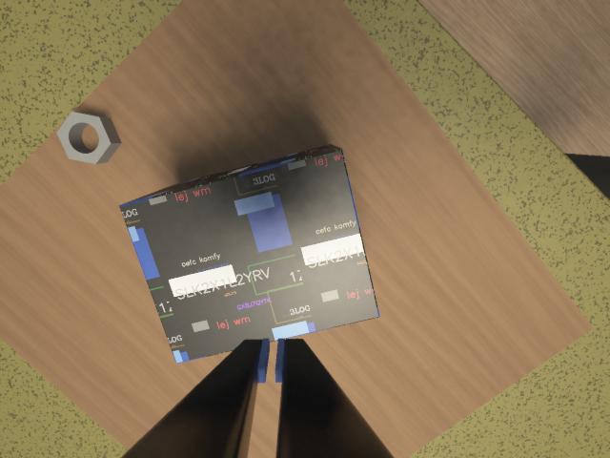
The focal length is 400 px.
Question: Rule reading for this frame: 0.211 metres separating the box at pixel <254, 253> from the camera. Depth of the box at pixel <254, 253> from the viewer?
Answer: From what you told me, 0.211 metres.

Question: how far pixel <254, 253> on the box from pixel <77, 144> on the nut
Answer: Straight line: 0.168 metres.

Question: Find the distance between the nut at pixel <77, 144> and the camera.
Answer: It's 0.283 metres away.

